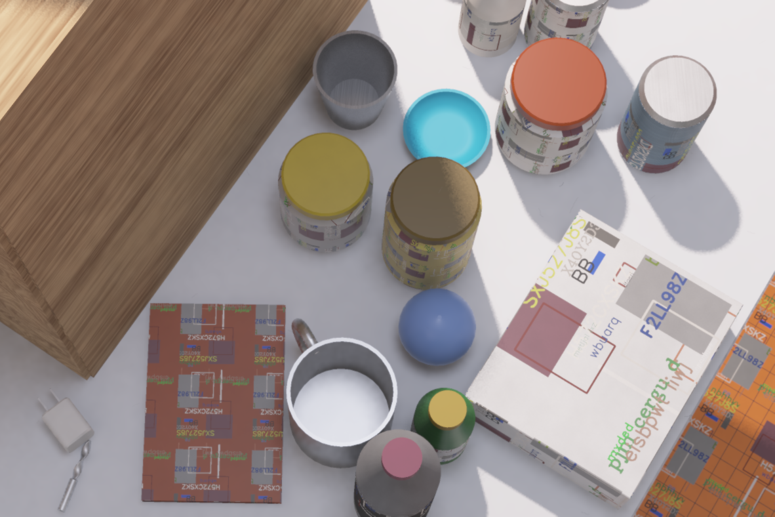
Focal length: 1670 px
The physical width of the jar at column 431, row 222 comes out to 8 cm.
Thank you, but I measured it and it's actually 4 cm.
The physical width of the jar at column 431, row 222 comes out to 4 cm.
